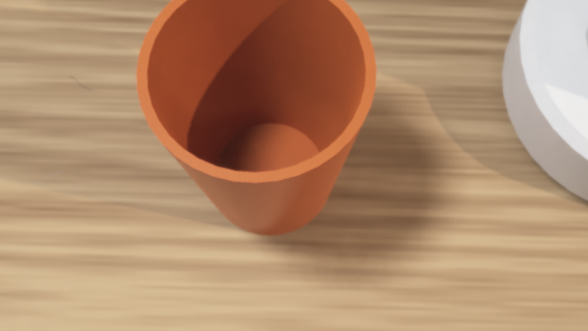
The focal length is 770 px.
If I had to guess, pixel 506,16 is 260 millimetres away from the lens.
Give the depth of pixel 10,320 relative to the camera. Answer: 281 millimetres
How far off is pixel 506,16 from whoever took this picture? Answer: 323 millimetres
